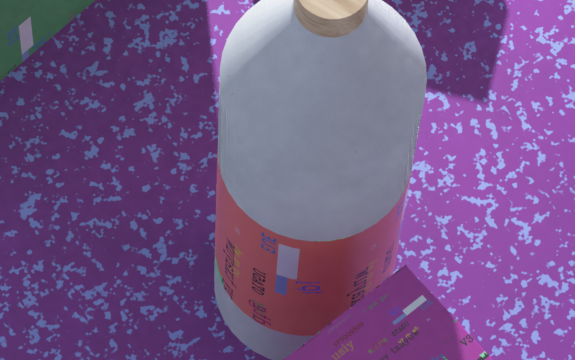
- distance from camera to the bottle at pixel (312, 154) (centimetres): 116
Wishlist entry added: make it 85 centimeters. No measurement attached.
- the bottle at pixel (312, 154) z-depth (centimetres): 116
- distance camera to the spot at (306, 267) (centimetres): 126
